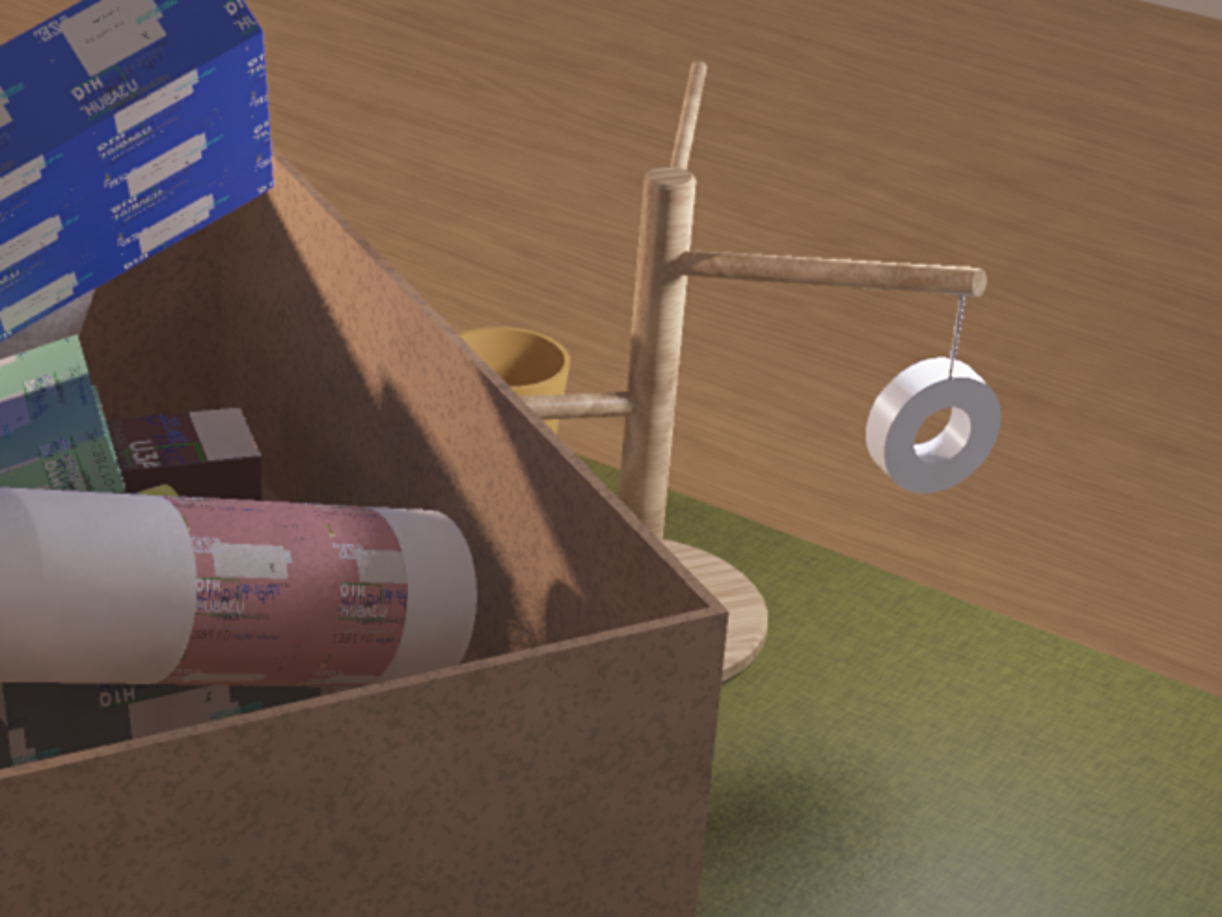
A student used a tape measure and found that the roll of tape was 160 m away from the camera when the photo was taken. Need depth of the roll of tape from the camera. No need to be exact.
About 155 centimetres, going by the photo. Is 160 m a typo?
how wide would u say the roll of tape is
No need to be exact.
7 centimetres
